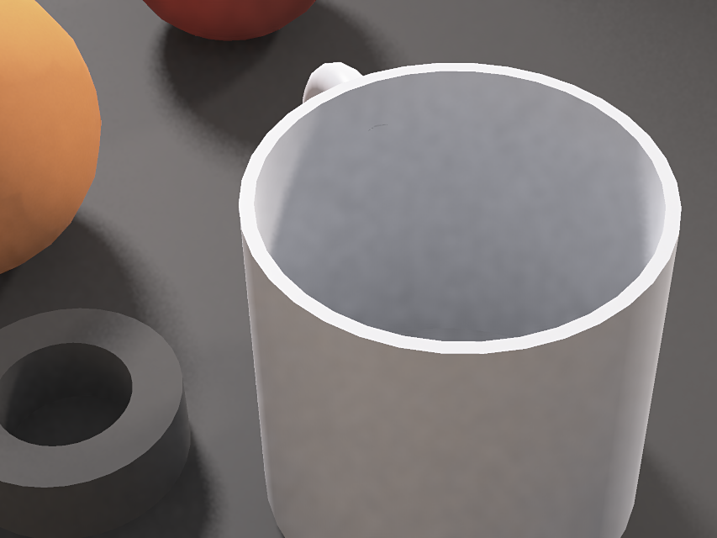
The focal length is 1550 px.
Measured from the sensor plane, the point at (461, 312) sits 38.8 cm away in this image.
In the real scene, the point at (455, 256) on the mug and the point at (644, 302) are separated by 9.1 cm, point to point.
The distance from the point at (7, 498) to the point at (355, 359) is 10.4 cm.
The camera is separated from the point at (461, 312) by 38.8 cm.
